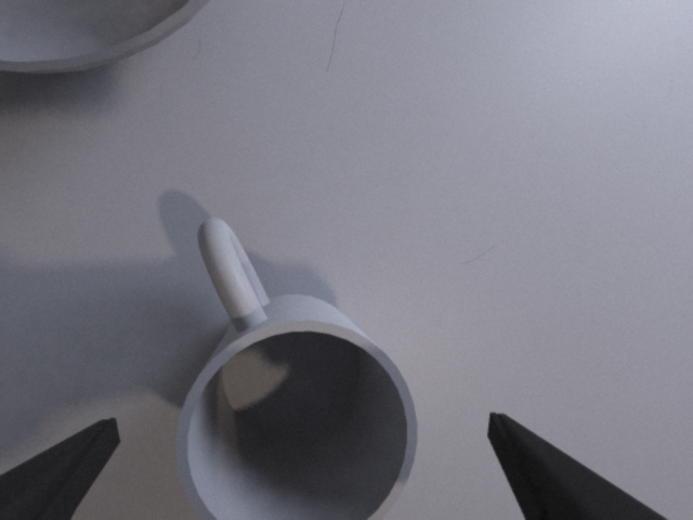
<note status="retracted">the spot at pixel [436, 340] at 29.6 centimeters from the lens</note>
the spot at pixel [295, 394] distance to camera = 19.8 centimeters
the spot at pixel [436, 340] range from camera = 21.2 centimeters
